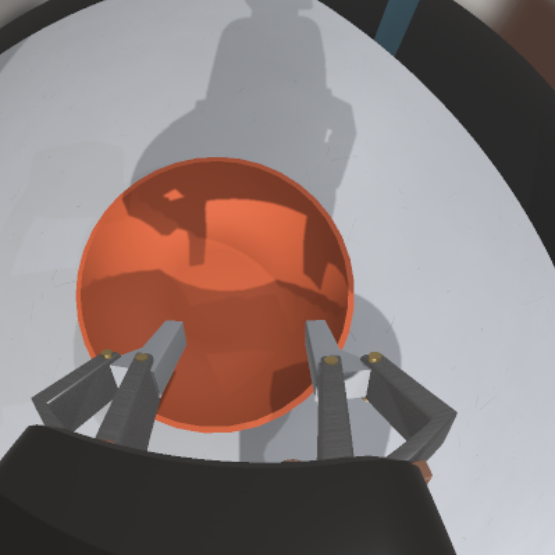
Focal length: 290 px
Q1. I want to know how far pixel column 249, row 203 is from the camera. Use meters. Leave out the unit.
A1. 0.159

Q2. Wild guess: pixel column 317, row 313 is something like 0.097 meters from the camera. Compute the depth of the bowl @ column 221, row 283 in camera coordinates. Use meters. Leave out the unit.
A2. 0.16

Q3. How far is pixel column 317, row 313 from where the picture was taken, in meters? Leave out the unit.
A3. 0.145

